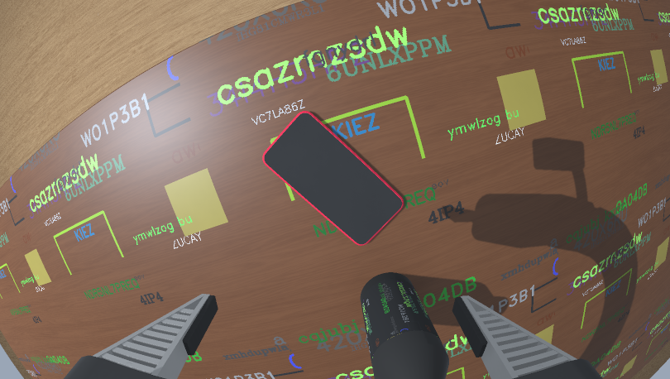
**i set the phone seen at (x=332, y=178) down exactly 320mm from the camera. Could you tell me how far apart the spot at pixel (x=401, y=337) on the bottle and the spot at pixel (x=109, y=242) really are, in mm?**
406

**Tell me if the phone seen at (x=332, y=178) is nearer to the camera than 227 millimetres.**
No

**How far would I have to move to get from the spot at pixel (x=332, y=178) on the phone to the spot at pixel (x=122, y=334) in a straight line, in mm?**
454

